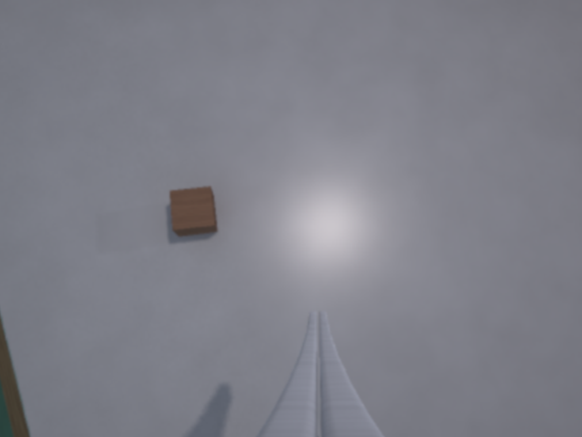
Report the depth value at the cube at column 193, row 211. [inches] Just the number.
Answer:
14.8
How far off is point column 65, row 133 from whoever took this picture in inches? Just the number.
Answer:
16.3
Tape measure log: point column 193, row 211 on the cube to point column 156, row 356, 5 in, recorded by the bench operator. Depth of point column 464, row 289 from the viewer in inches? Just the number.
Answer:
16.5
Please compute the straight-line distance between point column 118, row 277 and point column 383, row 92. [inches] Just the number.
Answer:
12.3
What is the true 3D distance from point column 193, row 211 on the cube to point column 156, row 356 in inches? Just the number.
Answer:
5
